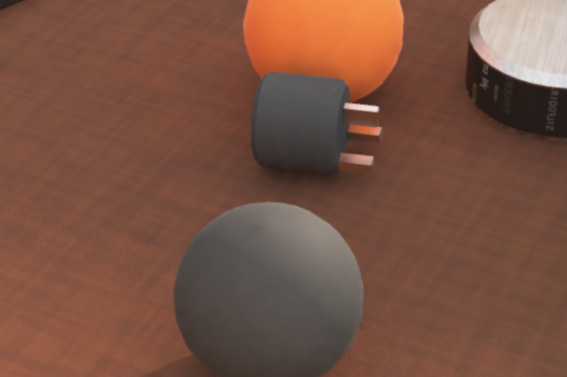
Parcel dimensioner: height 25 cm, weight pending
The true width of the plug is 4 cm.
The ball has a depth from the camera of 40.7 cm.
